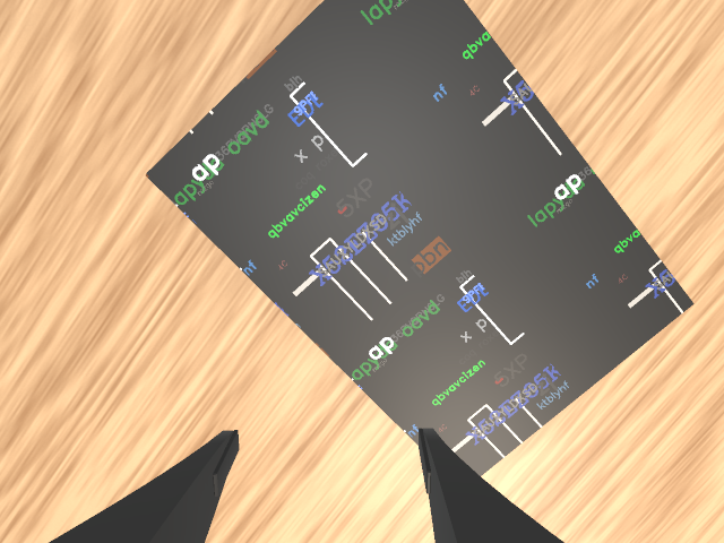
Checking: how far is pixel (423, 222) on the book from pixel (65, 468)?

The segment joining pixel (423, 222) on the book and pixel (65, 468) has a length of 189 mm.

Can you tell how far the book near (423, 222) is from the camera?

The camera depth at the book near (423, 222) is 203 mm.

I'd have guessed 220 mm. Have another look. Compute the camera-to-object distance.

Along the camera's viewing axis, the book near (423, 222) is 203 mm out.

